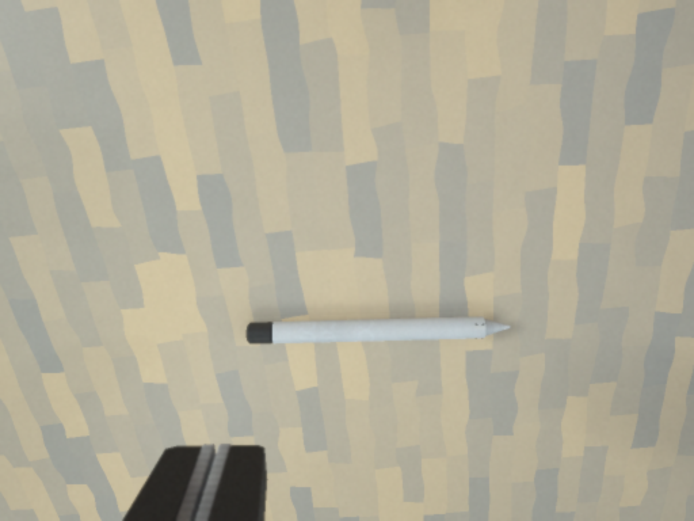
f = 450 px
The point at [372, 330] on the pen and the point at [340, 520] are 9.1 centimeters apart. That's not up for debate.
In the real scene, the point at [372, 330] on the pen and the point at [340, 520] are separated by 9.1 centimeters, point to point.
